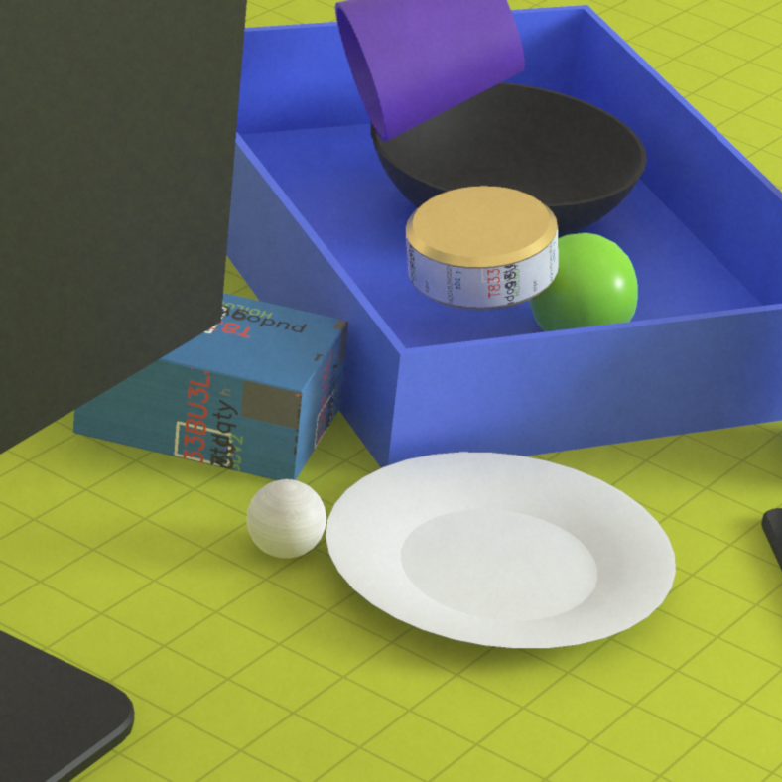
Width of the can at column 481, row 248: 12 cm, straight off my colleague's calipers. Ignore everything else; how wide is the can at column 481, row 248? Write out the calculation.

Physical size ≈ 12.0 cm (given)
There's nothing to calculate: the width is 12.0 cm.
